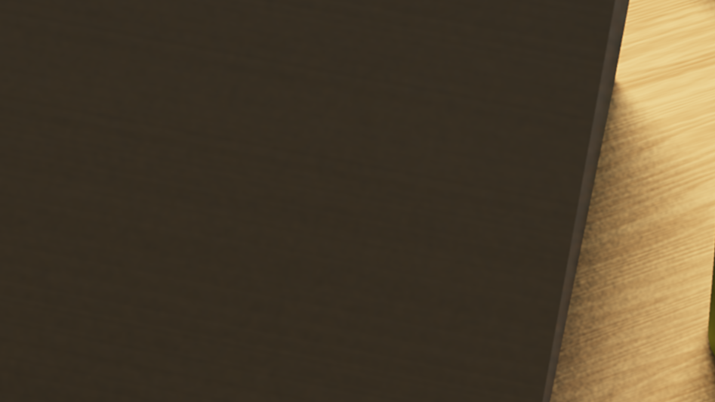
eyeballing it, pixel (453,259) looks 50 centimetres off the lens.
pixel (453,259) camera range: 56 centimetres
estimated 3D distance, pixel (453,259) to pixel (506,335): 2 centimetres
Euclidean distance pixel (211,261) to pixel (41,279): 4 centimetres
